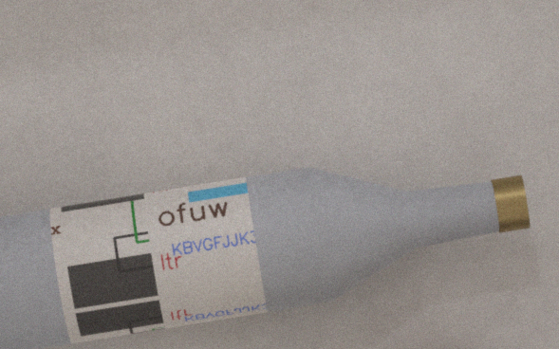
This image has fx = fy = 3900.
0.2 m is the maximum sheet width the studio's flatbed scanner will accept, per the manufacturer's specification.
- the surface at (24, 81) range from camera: 2.21 m.
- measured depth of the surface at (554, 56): 2.21 m.
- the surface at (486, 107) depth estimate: 2.21 m.
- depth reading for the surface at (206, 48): 2.21 m.
